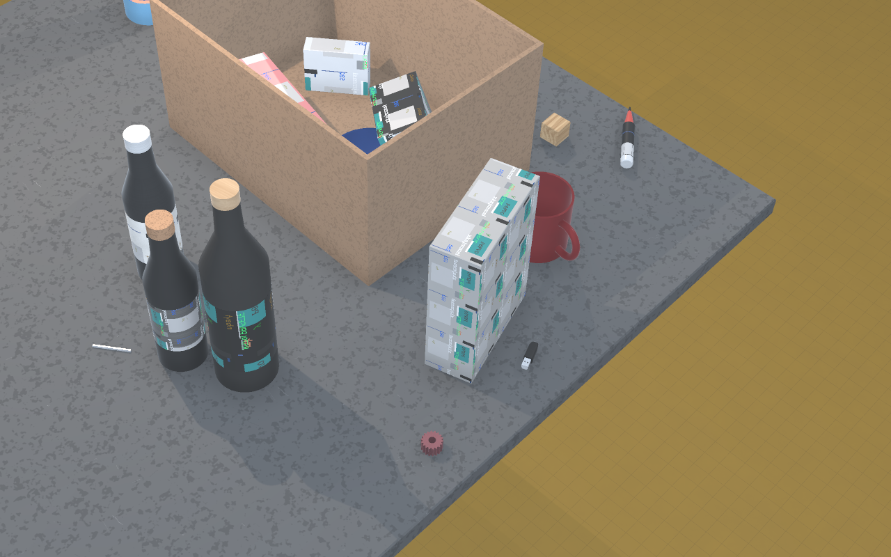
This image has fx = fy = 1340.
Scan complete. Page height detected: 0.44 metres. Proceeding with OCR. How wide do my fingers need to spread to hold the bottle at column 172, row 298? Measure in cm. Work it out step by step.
Distance: about 149.4 cm
Opposite edges: (146, 295), (197, 285)
Size in the image = sqrt((197 - 146)^2 + (295 - 285)^2) = 52 px
Physical size = distance * size in the image / focal length = 149.4 * 52 / 1340 = 5.8 cm
